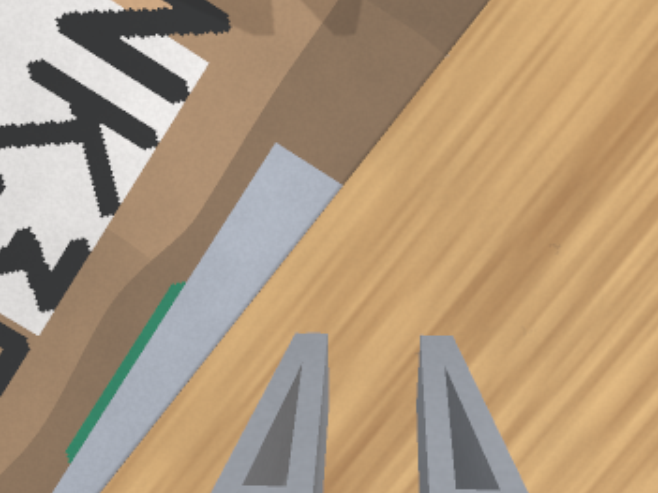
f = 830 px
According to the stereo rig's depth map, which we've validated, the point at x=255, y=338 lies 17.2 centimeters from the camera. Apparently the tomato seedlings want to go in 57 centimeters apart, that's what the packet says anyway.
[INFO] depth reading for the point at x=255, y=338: 17.2 centimeters
